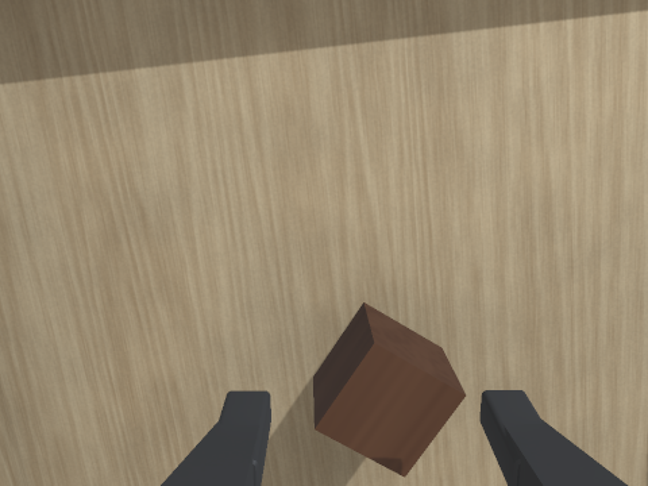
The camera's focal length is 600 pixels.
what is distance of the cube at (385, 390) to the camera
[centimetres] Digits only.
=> 15.1
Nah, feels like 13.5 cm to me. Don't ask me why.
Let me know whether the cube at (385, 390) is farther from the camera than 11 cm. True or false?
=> true
